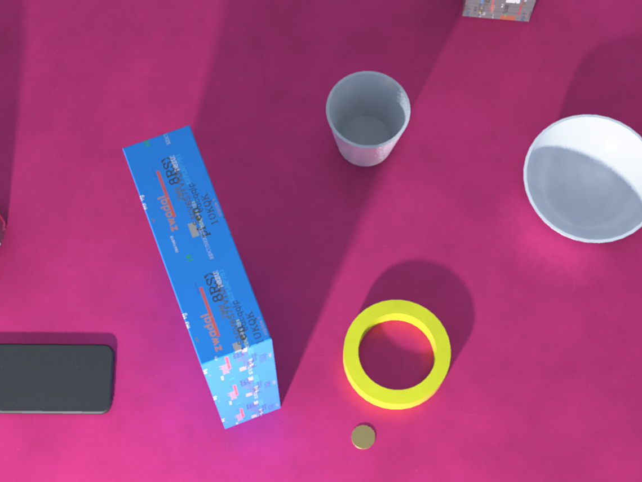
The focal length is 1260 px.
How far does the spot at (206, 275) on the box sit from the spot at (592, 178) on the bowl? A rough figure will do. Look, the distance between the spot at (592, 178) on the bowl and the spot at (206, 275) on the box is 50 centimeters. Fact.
The stated value is 50 centimeters.
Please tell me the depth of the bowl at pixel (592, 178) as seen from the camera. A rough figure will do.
The camera is 131 centimeters from the bowl at pixel (592, 178).
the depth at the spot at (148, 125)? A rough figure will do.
That's 133 centimeters.
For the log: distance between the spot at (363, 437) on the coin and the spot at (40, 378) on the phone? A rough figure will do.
It comes to 32 centimeters.
